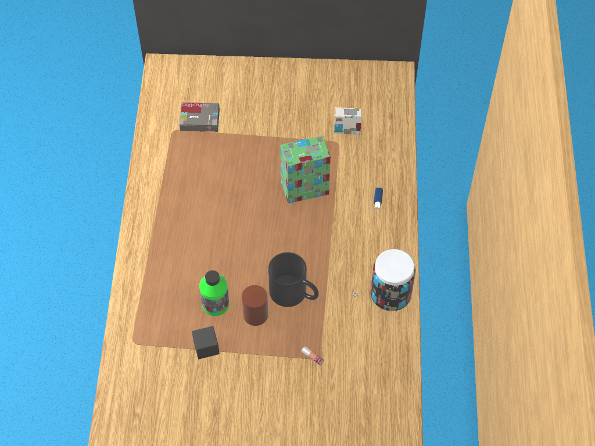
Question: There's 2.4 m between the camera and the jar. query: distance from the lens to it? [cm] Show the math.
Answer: Depth = 240.0 cm (as stated)
There's nothing to calculate: the depth is 240.0 cm.
